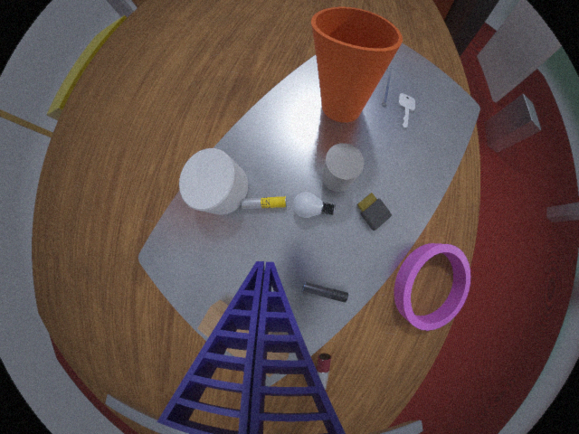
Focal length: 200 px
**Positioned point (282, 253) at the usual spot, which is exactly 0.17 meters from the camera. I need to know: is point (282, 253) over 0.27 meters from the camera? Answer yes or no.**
No

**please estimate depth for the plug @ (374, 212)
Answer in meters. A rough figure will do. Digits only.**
0.16

